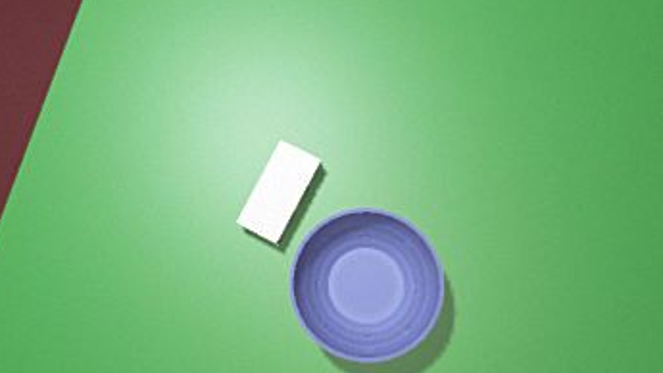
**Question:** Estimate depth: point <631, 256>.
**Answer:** 41.4 centimetres

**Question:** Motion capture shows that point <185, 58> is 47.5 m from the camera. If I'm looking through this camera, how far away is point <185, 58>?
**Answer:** I think there's been a mix-up: it looks like 47.5 centimetres, not 47.5 m.

